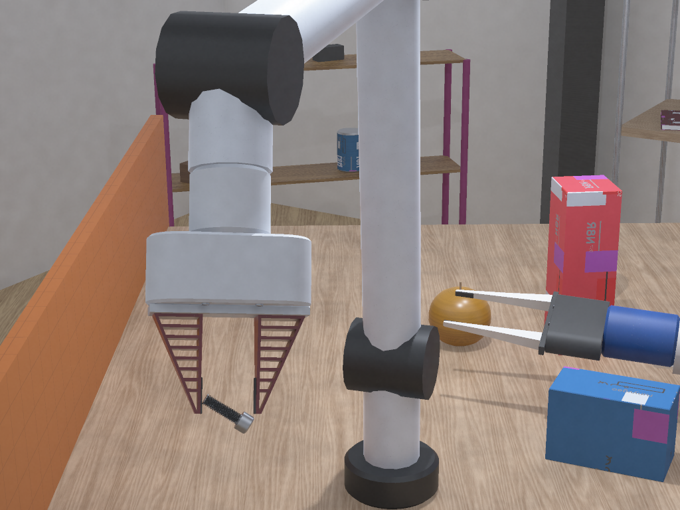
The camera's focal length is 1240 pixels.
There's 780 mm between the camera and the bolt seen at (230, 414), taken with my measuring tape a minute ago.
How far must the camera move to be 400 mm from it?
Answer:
It works out to 380 mm.
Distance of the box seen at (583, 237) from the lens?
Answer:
The box seen at (583, 237) has a depth from the camera of 1479 mm.
